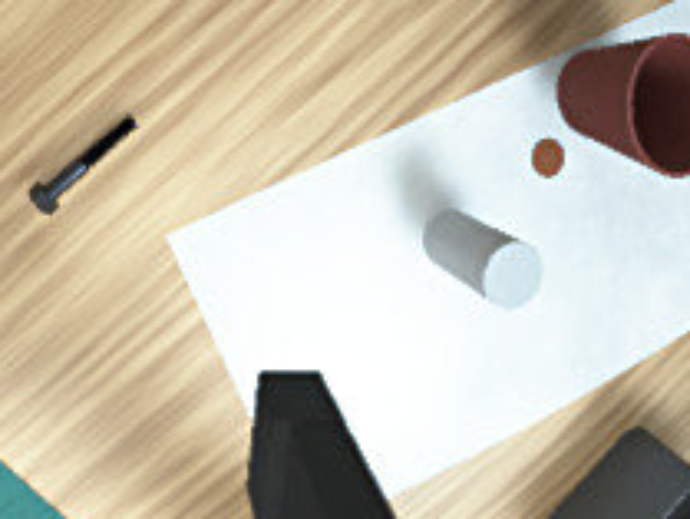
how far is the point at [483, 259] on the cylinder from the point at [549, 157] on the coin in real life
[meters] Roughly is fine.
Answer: 0.12 meters
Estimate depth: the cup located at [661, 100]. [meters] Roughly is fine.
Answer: 0.45 meters
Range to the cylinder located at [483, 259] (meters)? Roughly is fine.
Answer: 0.39 meters
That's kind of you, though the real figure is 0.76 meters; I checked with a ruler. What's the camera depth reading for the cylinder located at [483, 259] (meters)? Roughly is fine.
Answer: 0.76 meters
